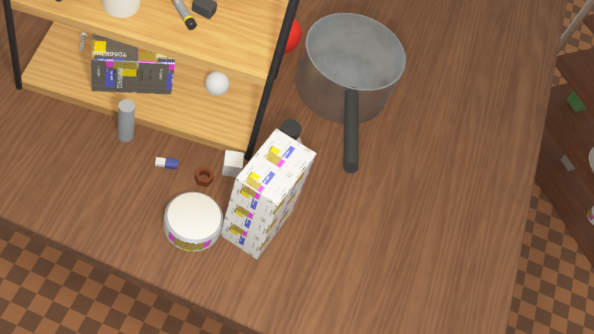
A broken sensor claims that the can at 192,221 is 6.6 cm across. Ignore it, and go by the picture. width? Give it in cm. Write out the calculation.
Distance ≈ 106.1 cm
Edge pixels: (163, 221), (222, 221)
Span in pixels = 222 − 163 = 59 px
Focal length ≈ 740 px
Real span = distance × span in pixels / focal length = 106.1 × 59 / 740 = 8.5 cm
